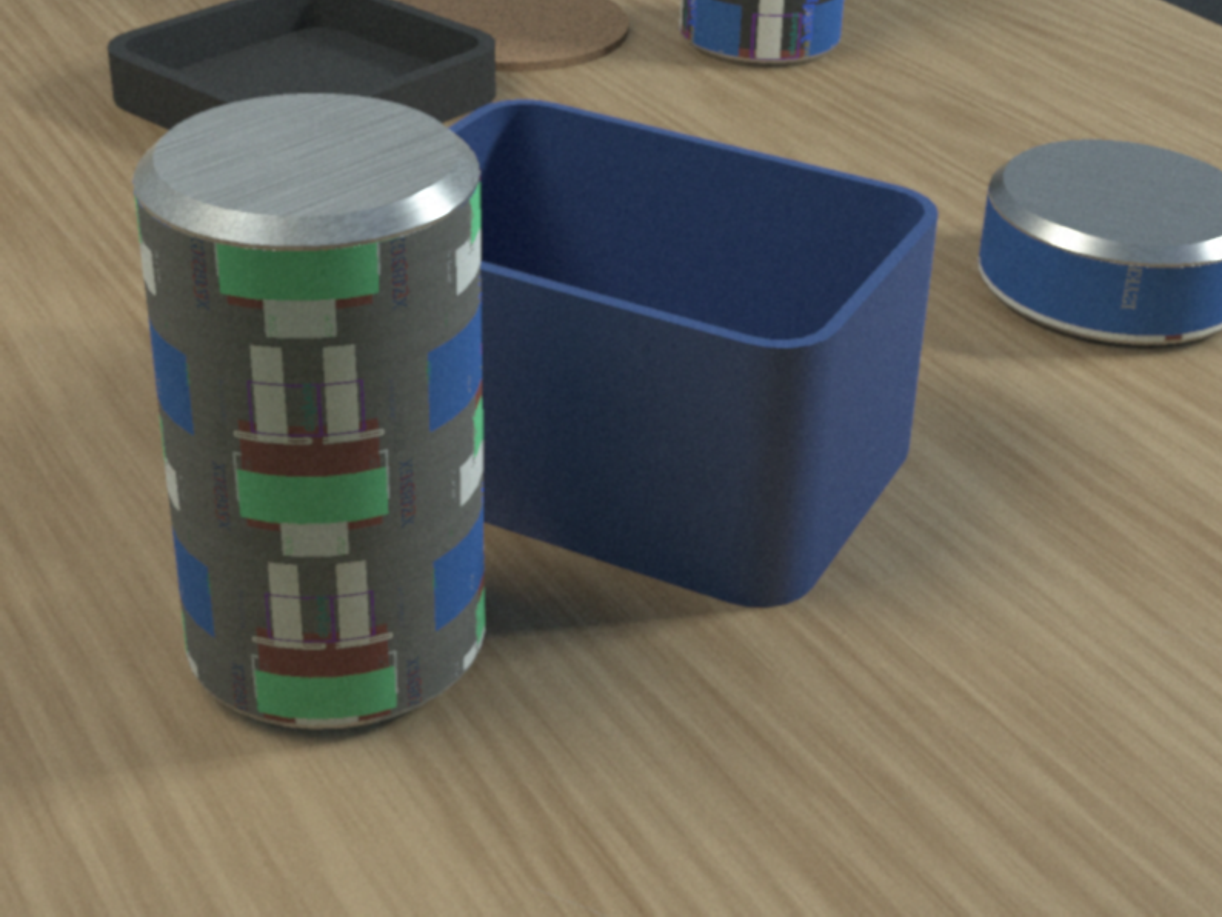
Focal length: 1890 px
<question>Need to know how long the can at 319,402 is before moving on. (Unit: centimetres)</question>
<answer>13.2 cm</answer>
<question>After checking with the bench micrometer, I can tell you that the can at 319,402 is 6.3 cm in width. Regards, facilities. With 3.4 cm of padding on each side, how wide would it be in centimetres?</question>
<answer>13.1 cm</answer>
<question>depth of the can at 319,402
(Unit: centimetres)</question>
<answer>35.6 cm</answer>
